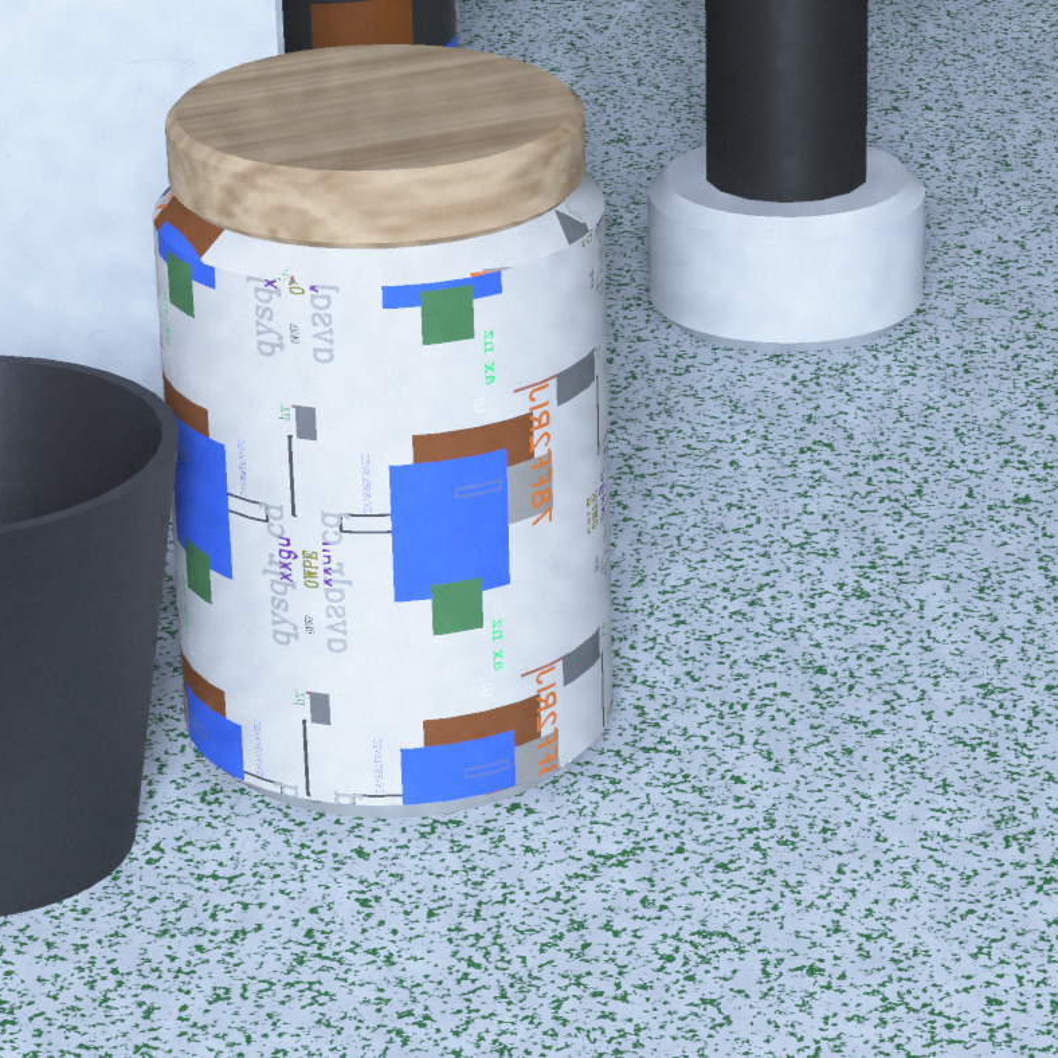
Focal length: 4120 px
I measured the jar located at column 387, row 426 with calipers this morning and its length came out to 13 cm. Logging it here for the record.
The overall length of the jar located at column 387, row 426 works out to 13 cm.
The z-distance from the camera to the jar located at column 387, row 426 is 65.4 cm.
